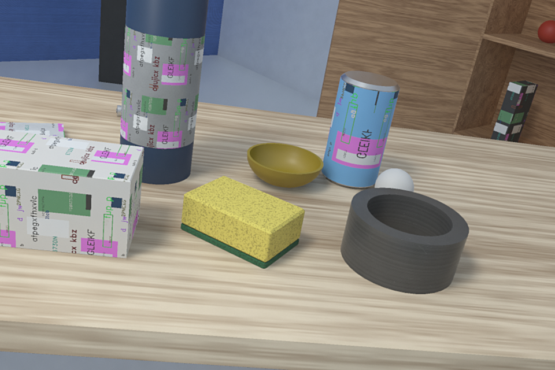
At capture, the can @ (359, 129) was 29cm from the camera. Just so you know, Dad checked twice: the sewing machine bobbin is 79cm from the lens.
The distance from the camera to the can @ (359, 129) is 29cm.
